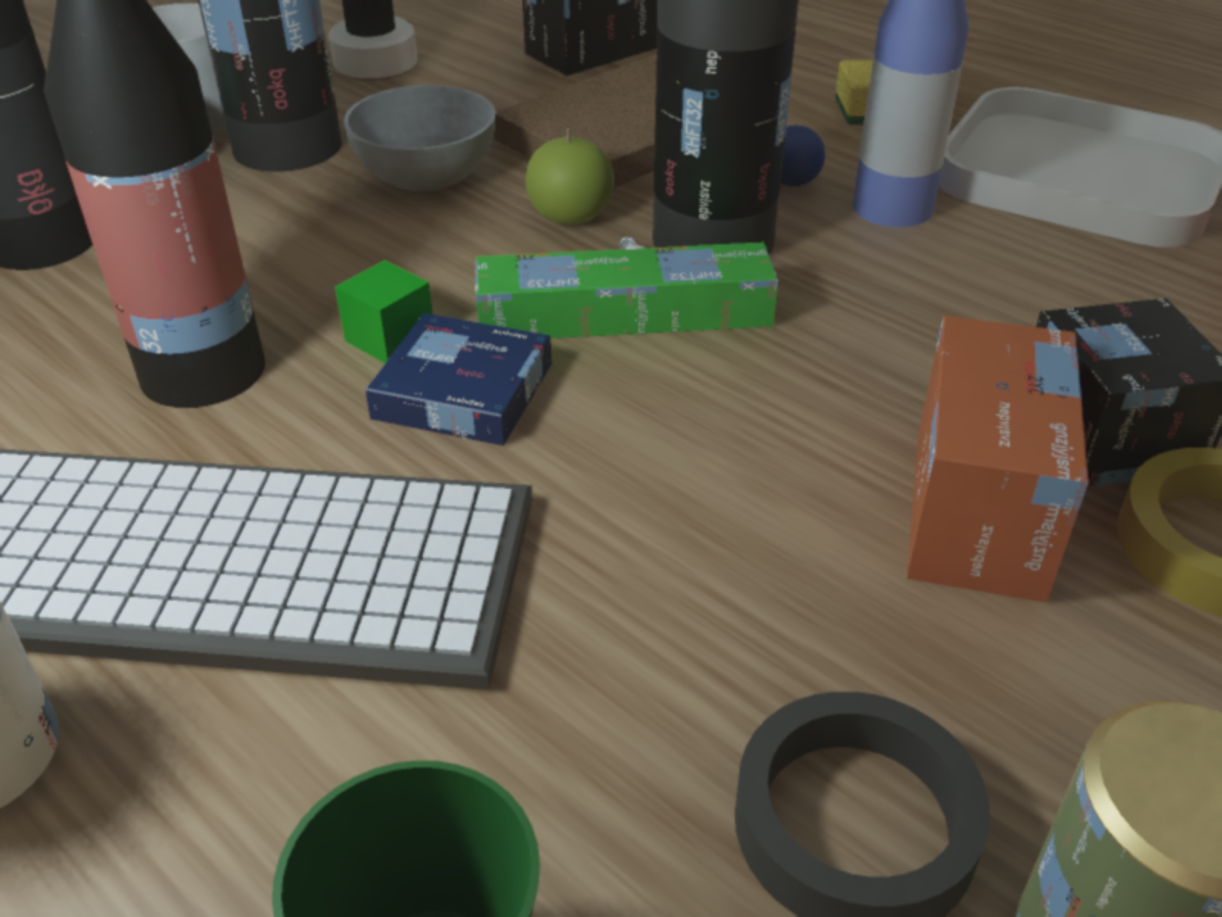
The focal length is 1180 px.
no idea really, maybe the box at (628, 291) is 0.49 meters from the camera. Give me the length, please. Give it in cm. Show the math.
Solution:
Distance ≈ 74.1 cm
Edge pixels: (476, 299), (777, 284)
Size in the image = √((777 − 476)² + (299 − 284)²) = 301 px
True size = distance × size in the image ÷ focal length = 74.1 × 301 ÷ 1180 = 18.9 cm
